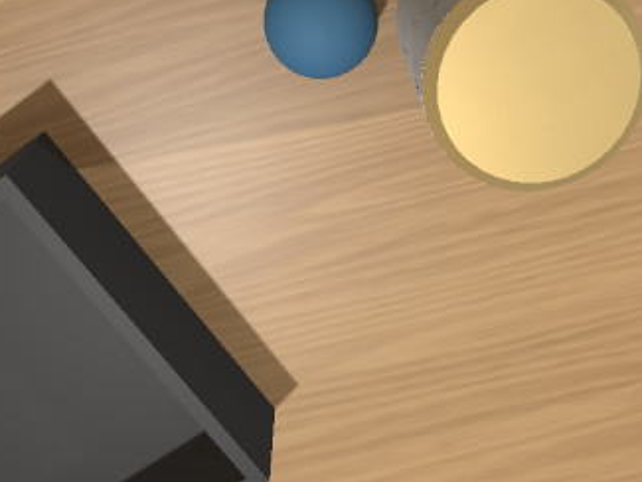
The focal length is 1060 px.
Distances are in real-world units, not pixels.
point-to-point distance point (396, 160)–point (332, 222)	1.5 in
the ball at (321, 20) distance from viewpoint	14.8 in
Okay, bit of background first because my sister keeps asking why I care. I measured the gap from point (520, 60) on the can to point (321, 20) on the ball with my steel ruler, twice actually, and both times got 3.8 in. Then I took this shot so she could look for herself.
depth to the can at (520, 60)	11.7 in
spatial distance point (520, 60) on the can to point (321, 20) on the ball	3.8 in
